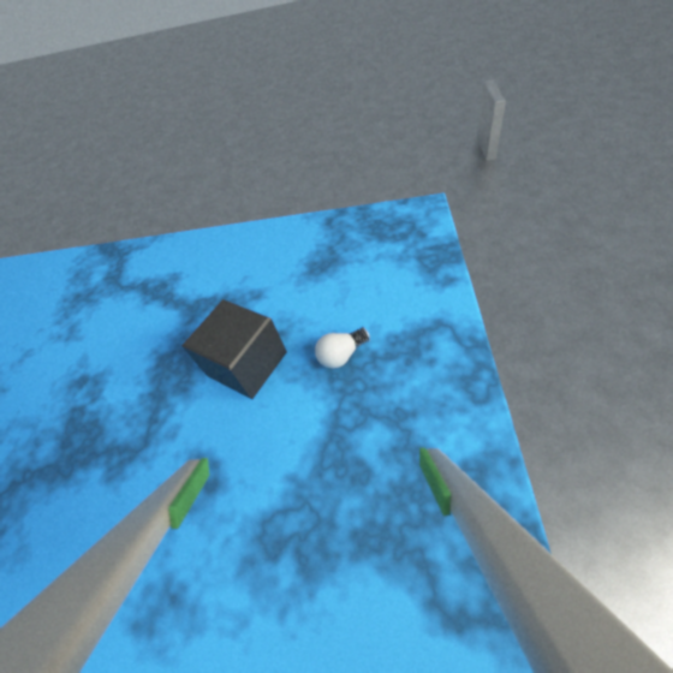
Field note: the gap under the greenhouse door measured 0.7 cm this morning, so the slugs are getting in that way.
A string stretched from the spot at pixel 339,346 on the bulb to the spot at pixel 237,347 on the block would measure 6.5 cm.
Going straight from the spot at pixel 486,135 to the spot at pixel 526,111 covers 42.9 cm.
